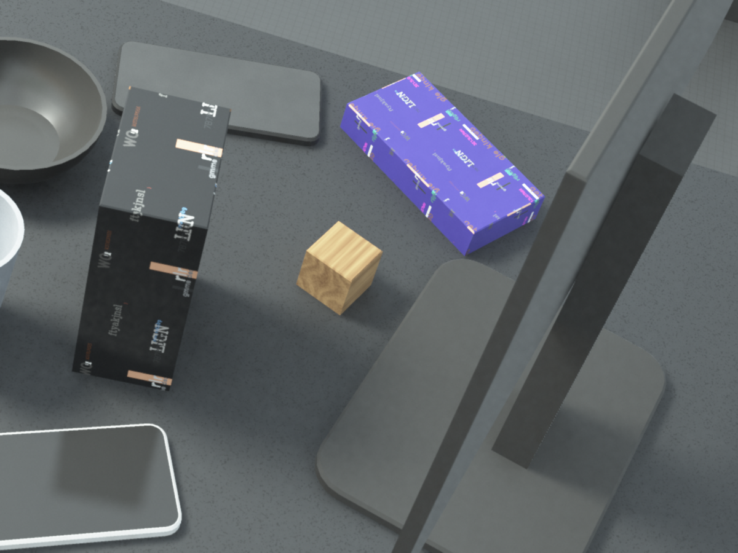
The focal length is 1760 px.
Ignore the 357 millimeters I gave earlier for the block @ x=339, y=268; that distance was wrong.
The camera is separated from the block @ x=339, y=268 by 1117 millimeters.
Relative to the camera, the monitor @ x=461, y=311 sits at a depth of 1152 millimeters.
